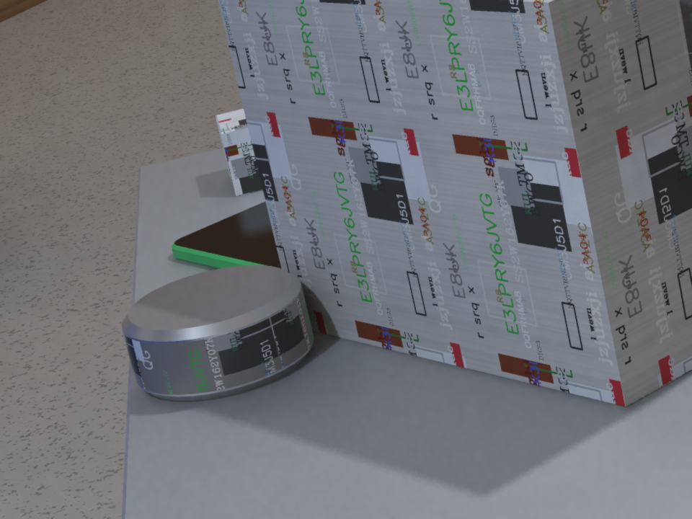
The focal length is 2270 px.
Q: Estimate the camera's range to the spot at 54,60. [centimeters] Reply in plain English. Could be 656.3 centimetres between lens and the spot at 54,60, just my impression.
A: The depth of the spot at 54,60 is 495.6 centimetres.
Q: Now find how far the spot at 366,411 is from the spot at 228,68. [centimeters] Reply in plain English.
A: Taking depth into account, the spot at 228,68 and the spot at 366,411 are 359 centimetres apart.
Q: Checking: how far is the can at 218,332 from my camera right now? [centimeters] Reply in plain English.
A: Measured from the camera, the can at 218,332 is 100.6 centimetres away.
